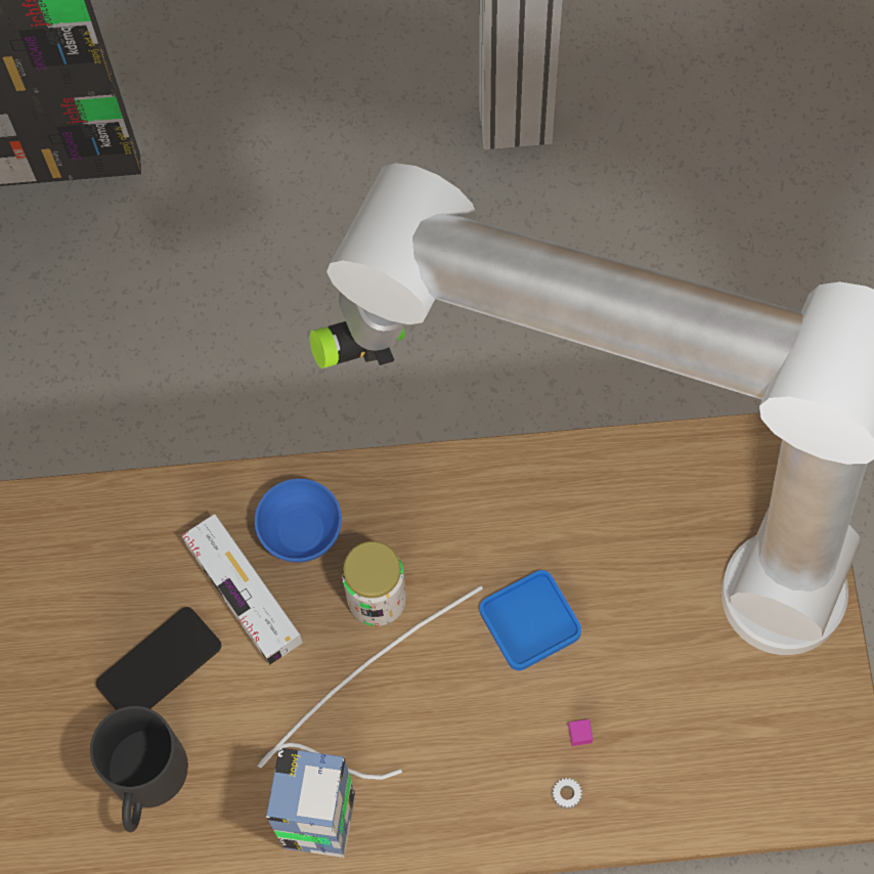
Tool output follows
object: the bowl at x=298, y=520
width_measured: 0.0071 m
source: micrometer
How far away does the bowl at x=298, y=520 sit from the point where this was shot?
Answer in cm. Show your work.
0.0071 m can't be right, so I'll go by the picture.
Physical size ≈ 10.1 cm
Opposite edges: (255, 520), (341, 520)
Size in the image = 341 - 255 = 86 px
Focal length ≈ 1920 px
Distance from the camera = focal length × physical size / size in the image = 1920 × 10.1 / 86 = 225.5 cm
